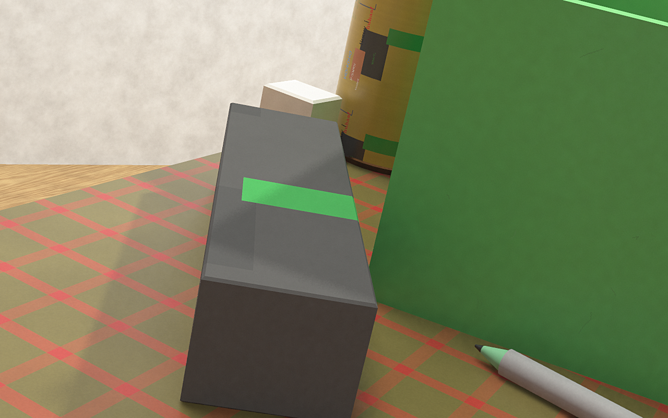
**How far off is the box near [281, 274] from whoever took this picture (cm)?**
26.6 cm

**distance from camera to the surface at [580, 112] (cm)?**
31.2 cm

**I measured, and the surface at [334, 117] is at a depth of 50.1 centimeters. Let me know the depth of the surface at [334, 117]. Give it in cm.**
50.1 cm

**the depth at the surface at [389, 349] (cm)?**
32.4 cm

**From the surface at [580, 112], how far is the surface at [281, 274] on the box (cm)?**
11.6 cm

